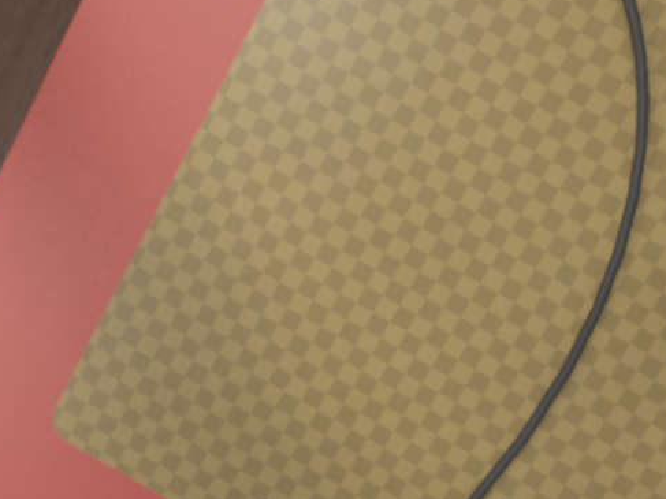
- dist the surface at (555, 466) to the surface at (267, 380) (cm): 14.6
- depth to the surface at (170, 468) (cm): 28.7
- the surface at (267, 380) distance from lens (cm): 27.8
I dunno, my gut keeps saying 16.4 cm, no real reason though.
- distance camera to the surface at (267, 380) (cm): 27.8
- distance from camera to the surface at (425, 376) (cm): 27
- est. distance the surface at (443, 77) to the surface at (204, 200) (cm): 12.8
